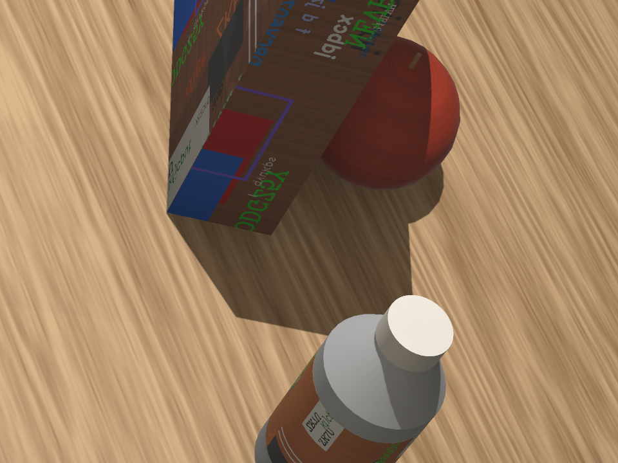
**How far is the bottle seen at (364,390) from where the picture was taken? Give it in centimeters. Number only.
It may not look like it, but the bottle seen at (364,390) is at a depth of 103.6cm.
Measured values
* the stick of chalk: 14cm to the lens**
103.6

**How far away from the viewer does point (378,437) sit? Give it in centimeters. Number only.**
104.9

